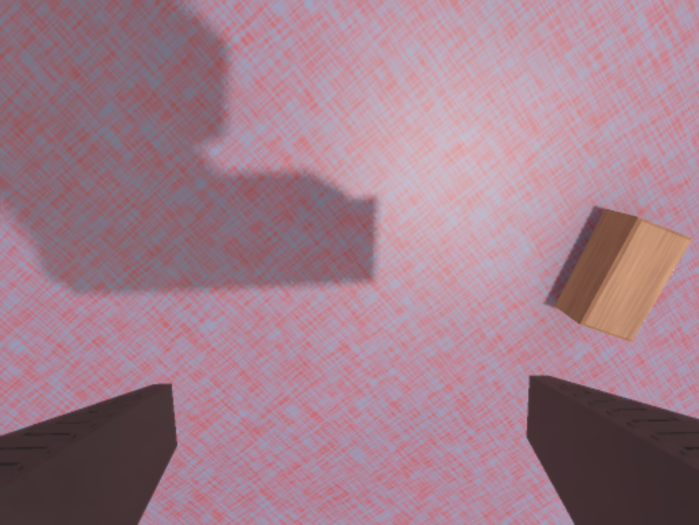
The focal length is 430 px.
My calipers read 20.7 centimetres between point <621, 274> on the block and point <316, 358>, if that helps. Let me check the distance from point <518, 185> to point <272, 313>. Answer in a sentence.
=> I get 18.6 centimetres.
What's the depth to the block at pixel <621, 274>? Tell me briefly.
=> 26.4 centimetres.
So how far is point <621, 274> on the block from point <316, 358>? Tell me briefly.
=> 20.7 centimetres
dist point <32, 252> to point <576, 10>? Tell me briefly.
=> 36.8 centimetres
